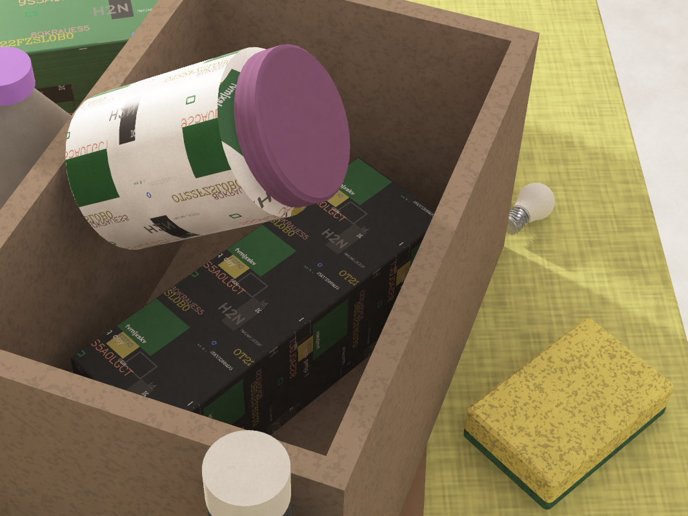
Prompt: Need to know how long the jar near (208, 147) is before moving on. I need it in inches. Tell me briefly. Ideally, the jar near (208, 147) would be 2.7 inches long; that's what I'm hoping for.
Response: Roughly 5.3 inches.

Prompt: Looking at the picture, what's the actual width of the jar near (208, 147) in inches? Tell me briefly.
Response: roughly 3 inches

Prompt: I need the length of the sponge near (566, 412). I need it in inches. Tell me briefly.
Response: Looks like 4 inches.

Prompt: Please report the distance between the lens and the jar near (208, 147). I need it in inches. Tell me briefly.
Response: Around 22.2 inches.

